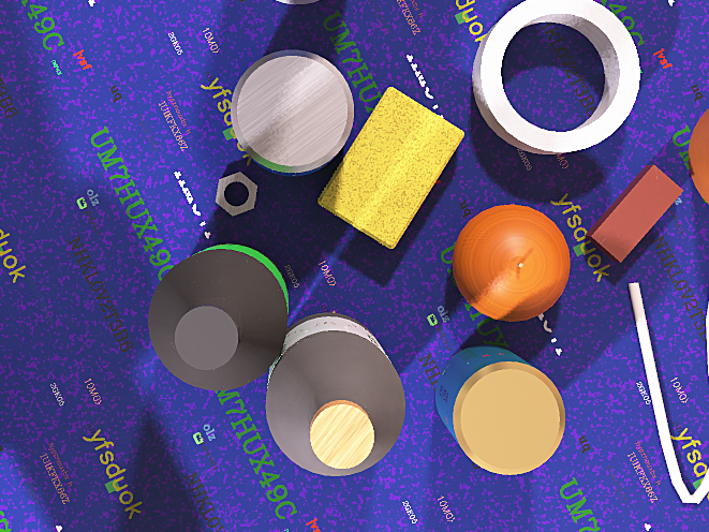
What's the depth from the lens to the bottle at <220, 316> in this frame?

It's roughly 74 cm from the lens.

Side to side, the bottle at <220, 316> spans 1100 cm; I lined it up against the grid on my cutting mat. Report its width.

1100 cm can't be right. It looks like about 7.5 cm.

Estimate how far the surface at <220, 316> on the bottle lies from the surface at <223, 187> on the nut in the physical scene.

It's about 29.5 cm.

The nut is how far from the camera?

Looks like 103 cm.

